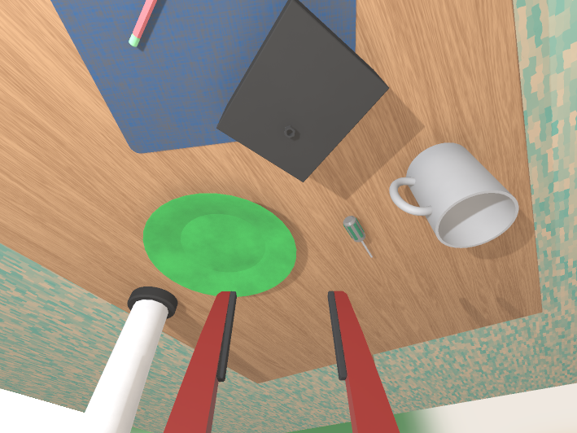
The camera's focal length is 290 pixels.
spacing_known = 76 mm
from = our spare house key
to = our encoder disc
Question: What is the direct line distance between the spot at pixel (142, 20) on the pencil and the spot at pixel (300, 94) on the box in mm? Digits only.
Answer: 164

